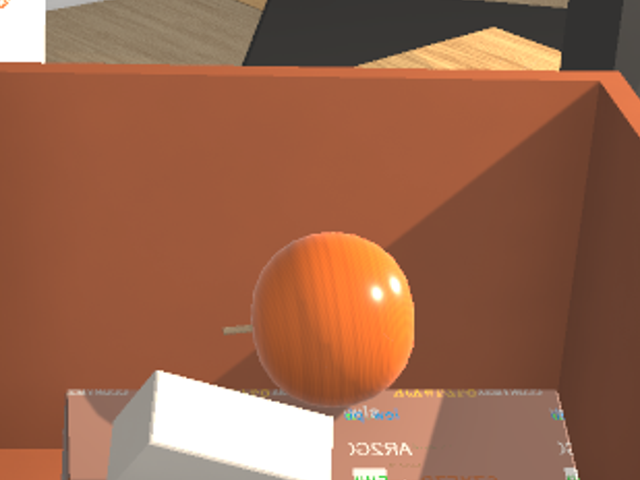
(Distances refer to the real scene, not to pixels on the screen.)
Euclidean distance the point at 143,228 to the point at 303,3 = 145.8 cm
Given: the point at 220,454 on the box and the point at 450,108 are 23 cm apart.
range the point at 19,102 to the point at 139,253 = 8 cm
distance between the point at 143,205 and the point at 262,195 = 4.7 cm
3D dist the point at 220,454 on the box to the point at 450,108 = 23 cm
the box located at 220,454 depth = 65.6 cm
